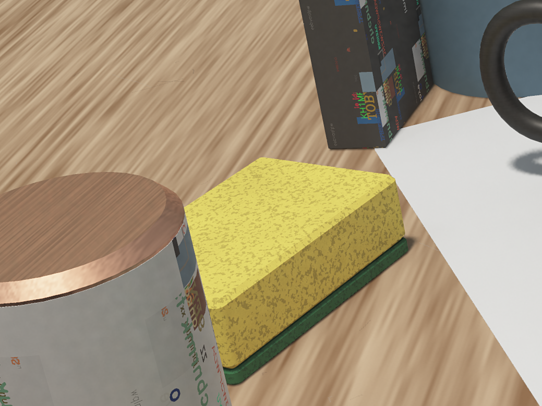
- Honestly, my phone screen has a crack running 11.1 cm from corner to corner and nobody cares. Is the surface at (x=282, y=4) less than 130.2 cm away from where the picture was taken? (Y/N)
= Y
